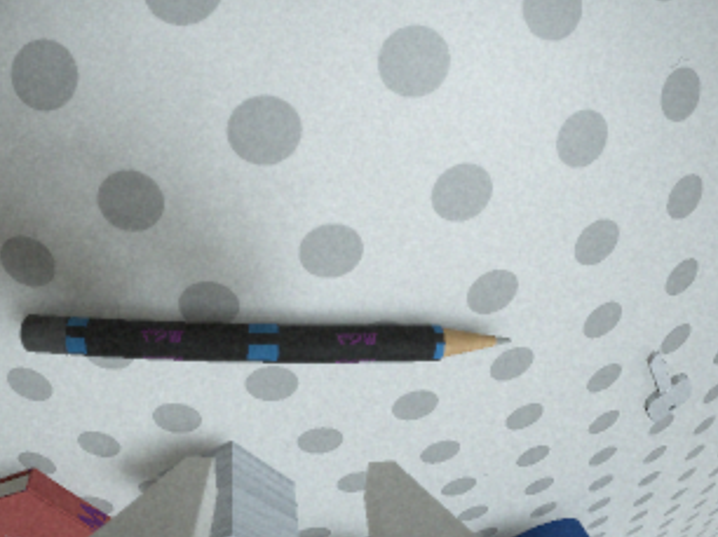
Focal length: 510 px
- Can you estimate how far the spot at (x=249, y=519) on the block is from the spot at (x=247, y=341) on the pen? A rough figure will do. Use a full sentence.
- The vector from the spot at (x=247, y=341) on the pen to the spot at (x=249, y=519) on the block has a length of 6 cm.
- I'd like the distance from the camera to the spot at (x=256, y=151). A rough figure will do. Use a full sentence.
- The distance from the camera to the spot at (x=256, y=151) is 11 cm.
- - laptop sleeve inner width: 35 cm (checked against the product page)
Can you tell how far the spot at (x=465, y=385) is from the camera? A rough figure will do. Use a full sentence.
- Along the camera's viewing axis, the spot at (x=465, y=385) is 16 cm out.
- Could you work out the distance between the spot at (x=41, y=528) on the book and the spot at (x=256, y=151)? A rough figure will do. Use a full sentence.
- The 3D distance between the spot at (x=41, y=528) on the book and the spot at (x=256, y=151) comes to 19 cm.
